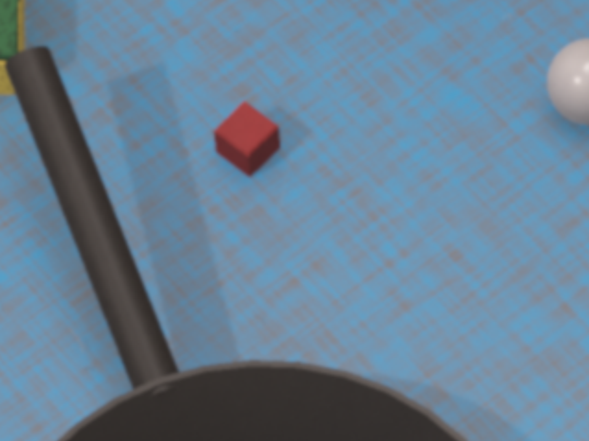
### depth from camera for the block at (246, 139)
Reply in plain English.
Depth: 2.16 metres.

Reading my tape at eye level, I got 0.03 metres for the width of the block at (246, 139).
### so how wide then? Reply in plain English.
0.03 metres wide.

